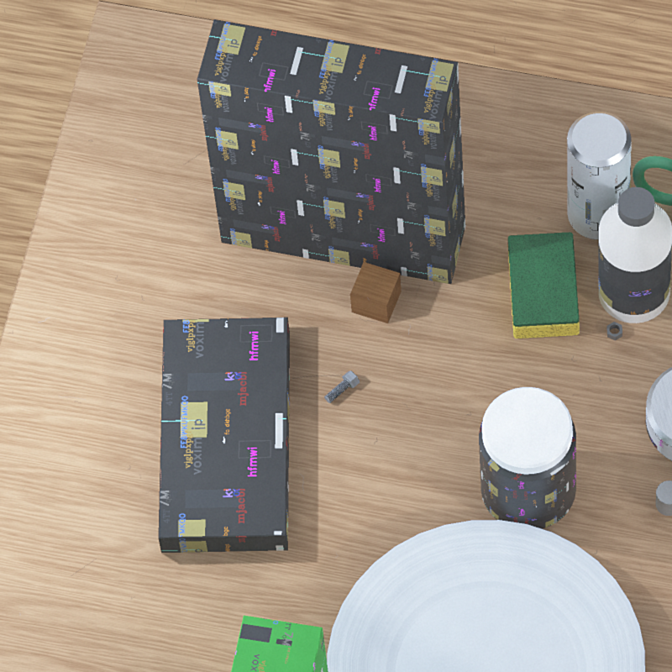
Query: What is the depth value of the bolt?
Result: 3.7 meters
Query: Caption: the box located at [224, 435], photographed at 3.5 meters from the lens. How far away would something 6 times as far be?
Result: 21 meters
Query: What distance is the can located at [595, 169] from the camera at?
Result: 3.5 meters
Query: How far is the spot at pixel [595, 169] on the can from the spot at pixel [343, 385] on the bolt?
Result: 0.27 meters
